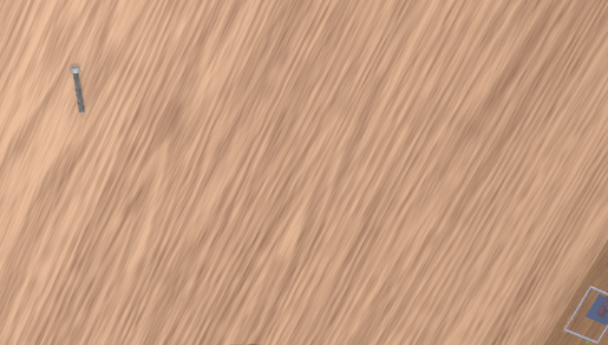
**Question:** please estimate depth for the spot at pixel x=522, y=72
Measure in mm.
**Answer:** 435

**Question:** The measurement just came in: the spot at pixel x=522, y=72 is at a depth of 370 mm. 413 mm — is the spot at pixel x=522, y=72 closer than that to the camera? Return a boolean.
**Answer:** True

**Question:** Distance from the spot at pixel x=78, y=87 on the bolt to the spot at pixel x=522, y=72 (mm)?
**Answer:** 197

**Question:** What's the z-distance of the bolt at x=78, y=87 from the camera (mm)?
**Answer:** 295

